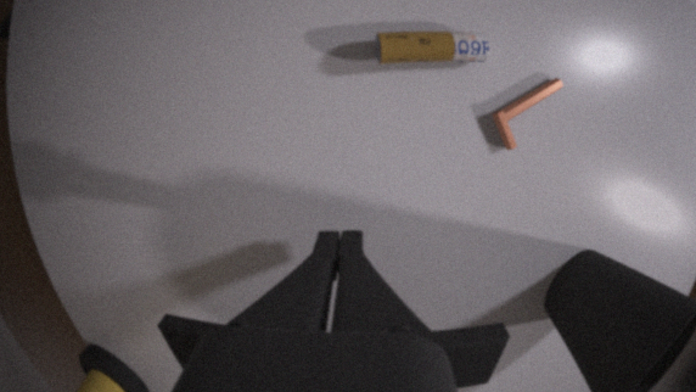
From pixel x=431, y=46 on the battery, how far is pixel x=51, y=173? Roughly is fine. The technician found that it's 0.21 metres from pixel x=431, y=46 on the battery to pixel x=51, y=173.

0.21 metres

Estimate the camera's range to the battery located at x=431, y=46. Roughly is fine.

0.08 metres

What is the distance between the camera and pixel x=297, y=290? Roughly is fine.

0.06 metres

